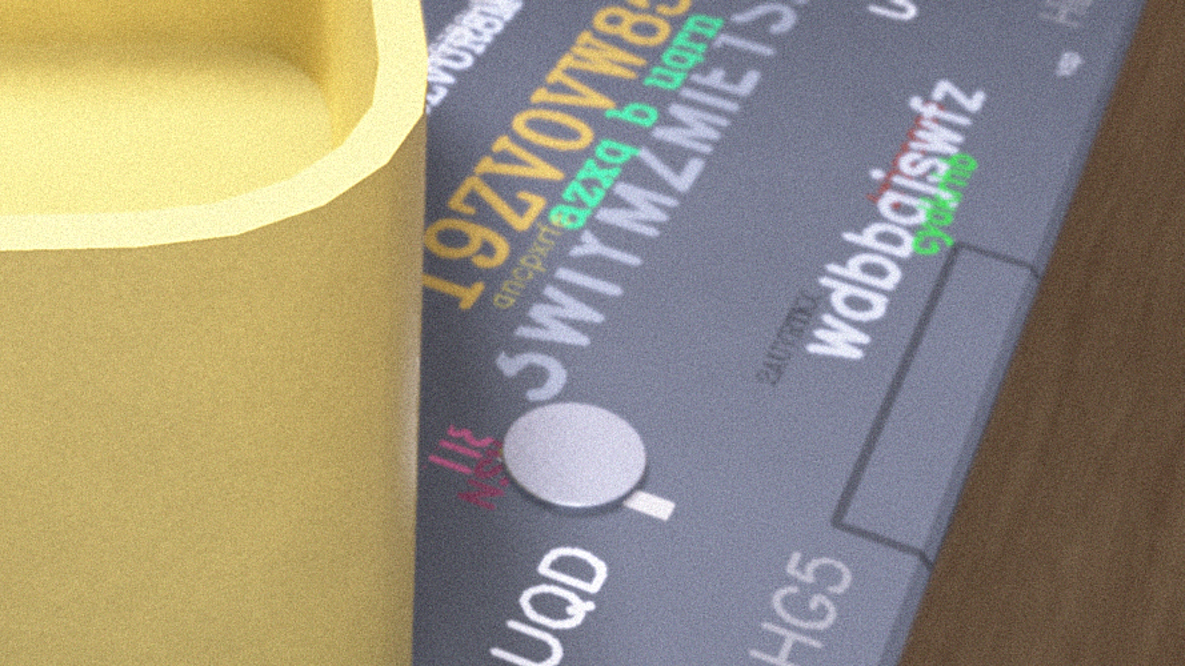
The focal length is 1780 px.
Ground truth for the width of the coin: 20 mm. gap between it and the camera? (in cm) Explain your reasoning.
Real size ~ 2.0 cm (given)
Endpoints: (501, 458), (645, 458)
Size in the image = 645 - 501 = 144 px
Depth = focal length * real size / size in the image = 1780 * 2.0 / 144 = 24.7 cm
